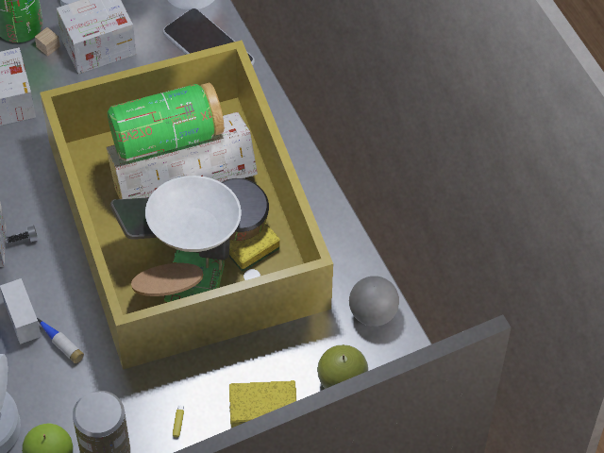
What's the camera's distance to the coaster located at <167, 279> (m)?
Roughly 2.48 m.

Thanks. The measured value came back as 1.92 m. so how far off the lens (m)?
1.92 m.

